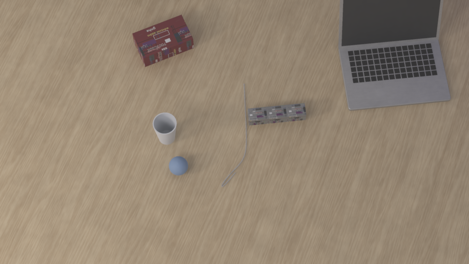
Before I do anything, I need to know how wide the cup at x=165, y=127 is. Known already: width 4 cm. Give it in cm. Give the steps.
Physical size ≈ 4.0 cm (your figure)
So the width is 4.0 cm.
